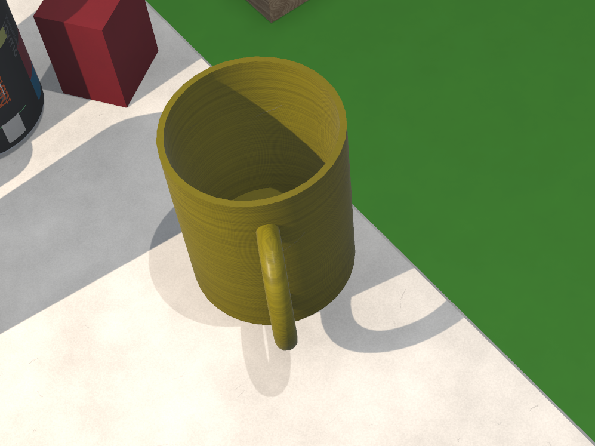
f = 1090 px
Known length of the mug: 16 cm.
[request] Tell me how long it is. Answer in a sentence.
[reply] The longest visible dimension of the mug is 16 cm.
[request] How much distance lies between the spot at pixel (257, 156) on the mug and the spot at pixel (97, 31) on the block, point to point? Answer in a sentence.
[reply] Taking depth into account, the spot at pixel (257, 156) on the mug and the spot at pixel (97, 31) on the block are 13.5 cm apart.
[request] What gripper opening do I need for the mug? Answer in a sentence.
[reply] The mug has a width of 9.9 cm.
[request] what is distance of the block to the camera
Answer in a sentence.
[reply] The scene depth at the block is 70.9 cm.
